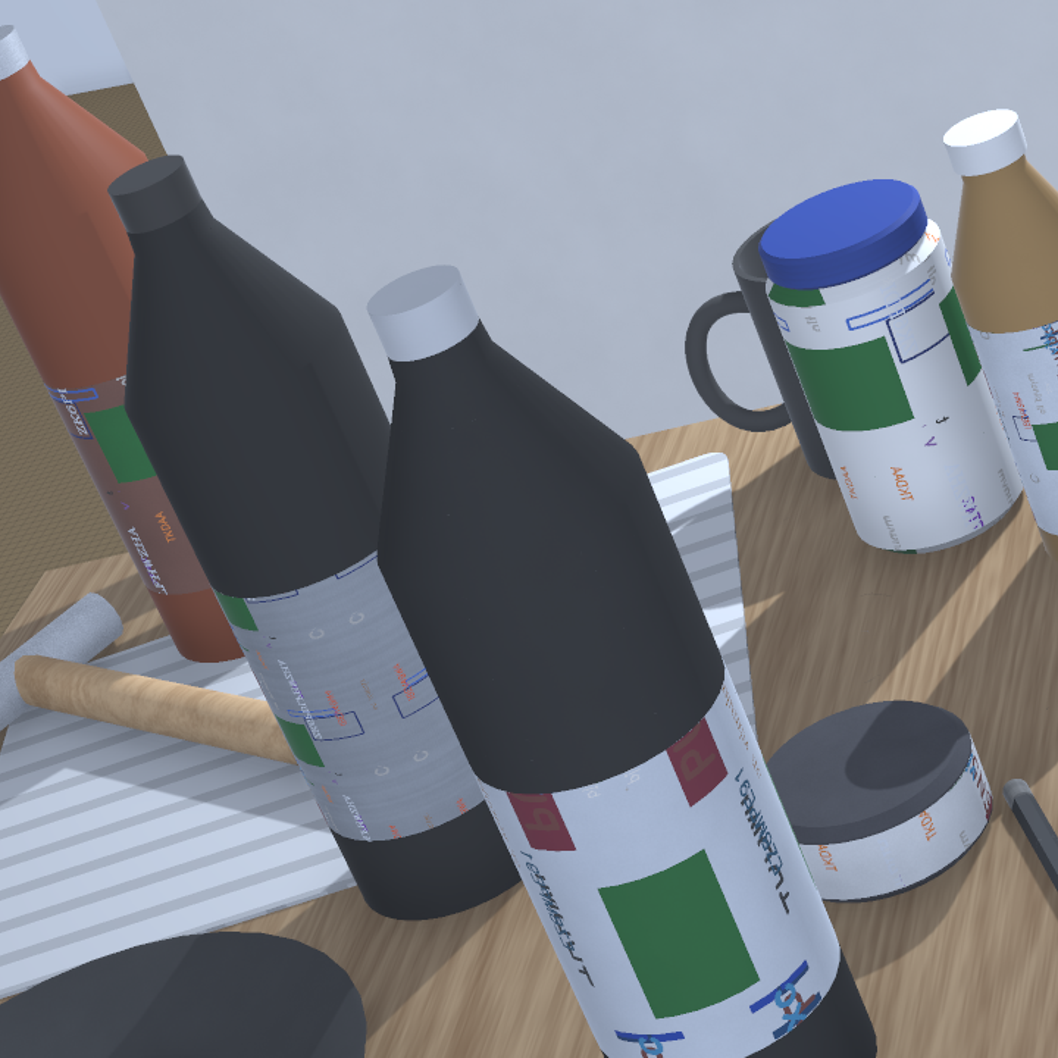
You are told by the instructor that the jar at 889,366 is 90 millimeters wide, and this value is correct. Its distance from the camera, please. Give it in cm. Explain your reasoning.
Real size = 9.0 cm, as given
Endpoints: (805, 396), (971, 341)
Apparent size = √((971 − 805)² + (396 − 341)²) = 175 px
Focal length ≈ 3110 px
Depth = focal length × real size / apparent size = 3110 × 9.0 / 175 = 159.9 cm
